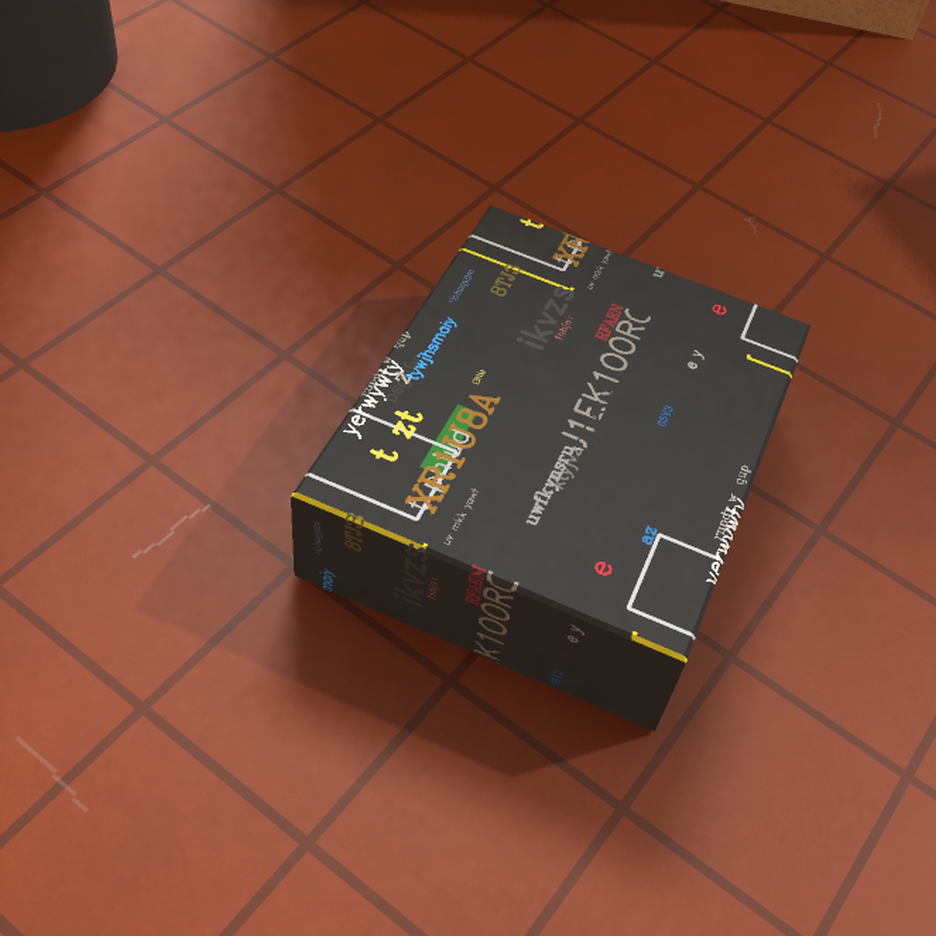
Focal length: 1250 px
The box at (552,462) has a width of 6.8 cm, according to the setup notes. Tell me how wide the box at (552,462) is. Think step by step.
Physical size ≈ 6.8 cm, as given
There's nothing to calculate: the width is 6.8 cm.
